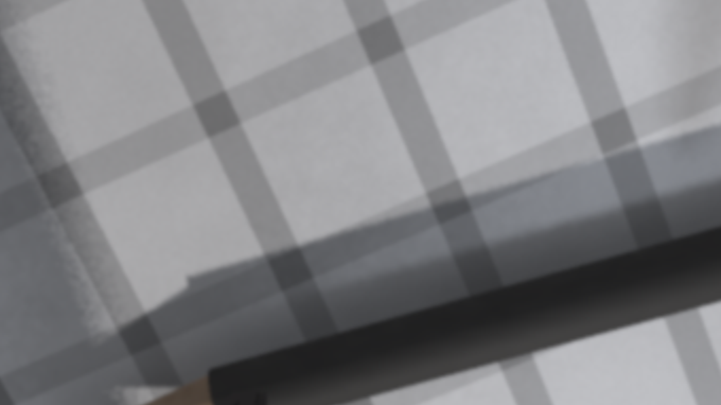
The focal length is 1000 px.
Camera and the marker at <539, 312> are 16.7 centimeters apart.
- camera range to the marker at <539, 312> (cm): 16.7
